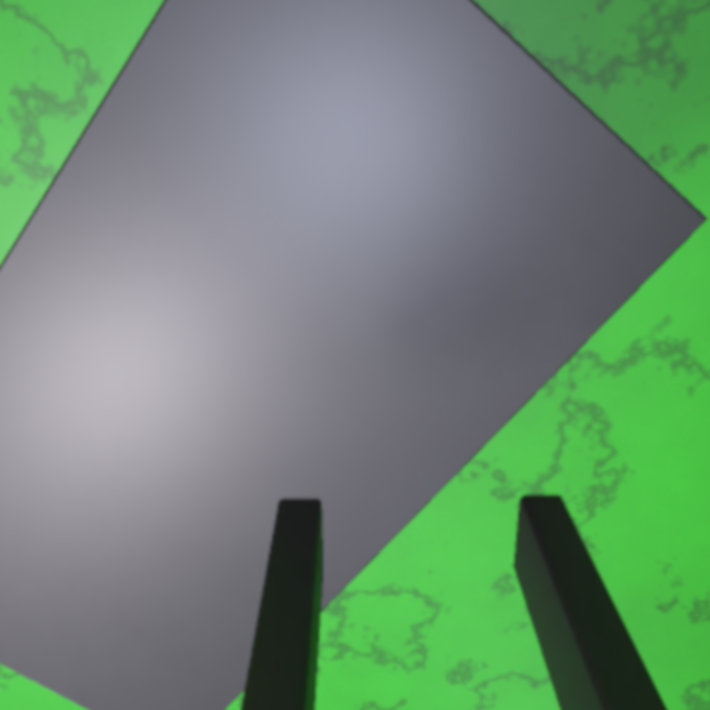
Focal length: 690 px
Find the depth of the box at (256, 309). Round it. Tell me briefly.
Approximately 15 cm.
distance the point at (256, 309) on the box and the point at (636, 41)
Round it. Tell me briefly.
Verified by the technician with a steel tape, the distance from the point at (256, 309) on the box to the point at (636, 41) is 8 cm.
I get 8 cm.
